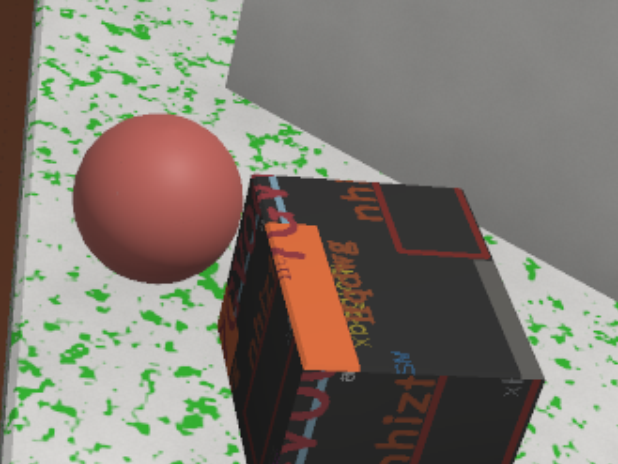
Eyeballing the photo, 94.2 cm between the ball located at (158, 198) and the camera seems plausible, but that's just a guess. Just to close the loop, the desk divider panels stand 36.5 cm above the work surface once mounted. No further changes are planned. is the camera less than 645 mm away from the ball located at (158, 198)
Yes.
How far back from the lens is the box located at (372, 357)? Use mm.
The box located at (372, 357) sits 347 mm from the camera.
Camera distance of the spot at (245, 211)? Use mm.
The spot at (245, 211) has a depth from the camera of 398 mm.
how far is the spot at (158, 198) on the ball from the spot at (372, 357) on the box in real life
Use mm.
Measured in 3D, the distance from the spot at (372, 357) on the box to the spot at (158, 198) on the ball is 81 mm.
